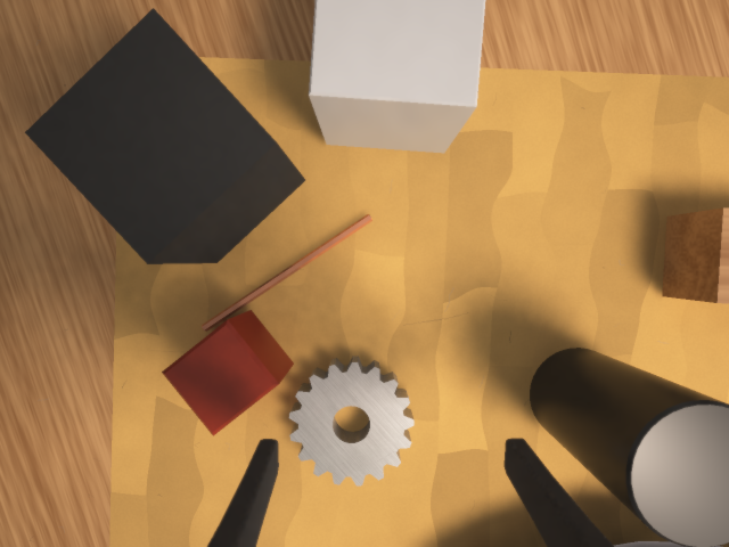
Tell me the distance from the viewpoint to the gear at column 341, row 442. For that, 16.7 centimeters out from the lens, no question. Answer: 16.7 centimeters
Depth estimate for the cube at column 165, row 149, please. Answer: about 12 centimeters
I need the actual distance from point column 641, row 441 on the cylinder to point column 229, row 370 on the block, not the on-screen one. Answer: about 13.5 centimeters
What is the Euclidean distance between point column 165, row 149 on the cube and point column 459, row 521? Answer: about 19.7 centimeters
